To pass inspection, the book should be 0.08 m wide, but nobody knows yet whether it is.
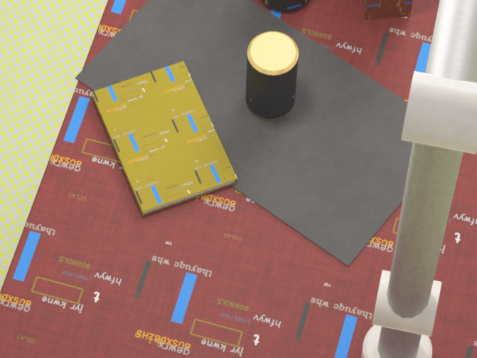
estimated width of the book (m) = 0.13
